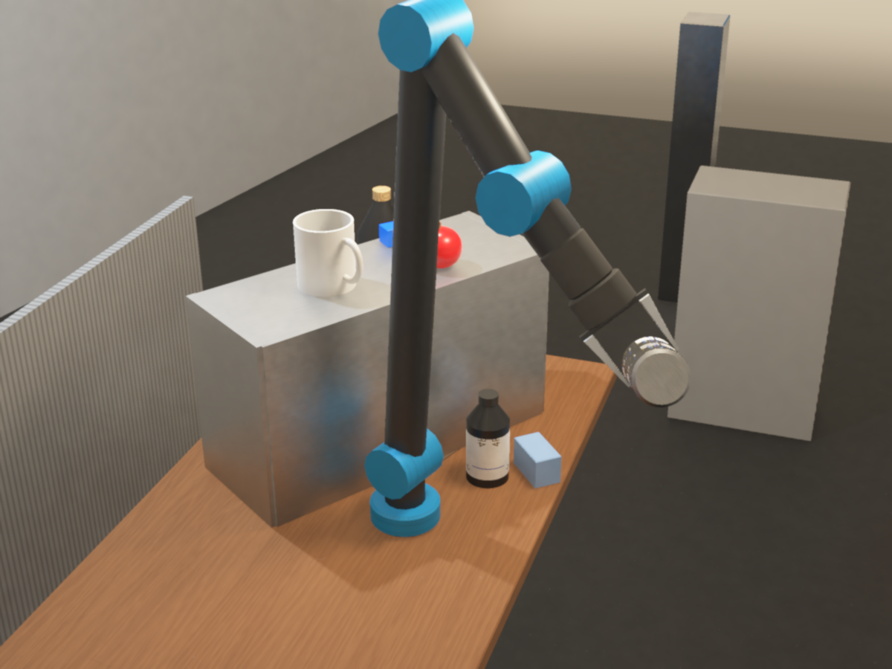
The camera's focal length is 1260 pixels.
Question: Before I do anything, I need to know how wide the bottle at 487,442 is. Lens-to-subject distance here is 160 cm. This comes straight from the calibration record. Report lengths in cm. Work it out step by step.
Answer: Distance ≈ 160.0 cm (as stated)
Edges: (466, 438), (509, 438)
Span in pixels = 509 − 466 = 43 px
Physical span = distance × span in pixels / focal length = 160.0 × 43 / 1260 = 5.5 cm
